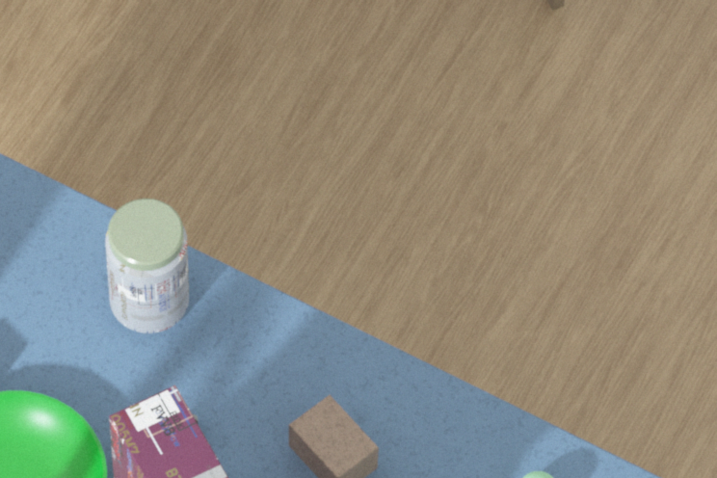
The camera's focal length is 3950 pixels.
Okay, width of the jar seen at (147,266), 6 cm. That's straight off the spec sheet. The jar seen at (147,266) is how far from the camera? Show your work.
Real size = 6.0 cm, as given
Edge pixels: (107, 268), (187, 263)
Size in the image = √((187 - 107)² + (268 - 263)²) = 80 px
Distance = focal length × real size / size in the image = 3950 × 6.0 / 80 = 296.2 cm
